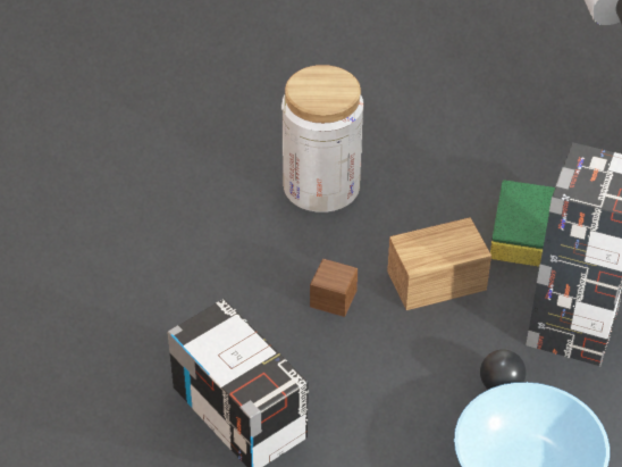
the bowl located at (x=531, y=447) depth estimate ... 1.4 m
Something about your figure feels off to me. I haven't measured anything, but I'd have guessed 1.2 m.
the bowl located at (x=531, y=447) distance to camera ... 1.4 m
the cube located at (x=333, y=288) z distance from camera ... 1.5 m
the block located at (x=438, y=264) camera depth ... 1.5 m
